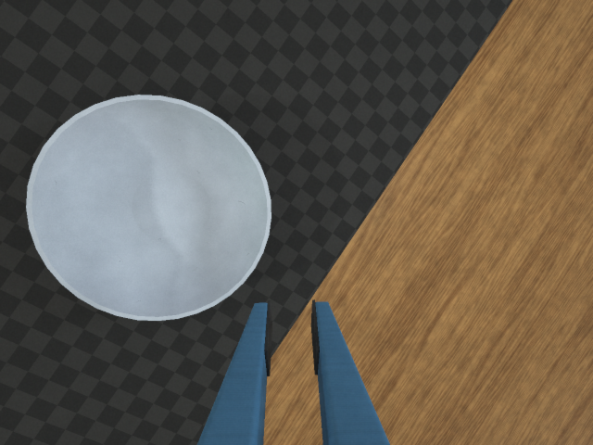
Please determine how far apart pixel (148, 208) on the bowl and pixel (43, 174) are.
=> 2.8 inches
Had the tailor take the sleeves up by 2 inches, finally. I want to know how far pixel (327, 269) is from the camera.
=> 11.3 inches
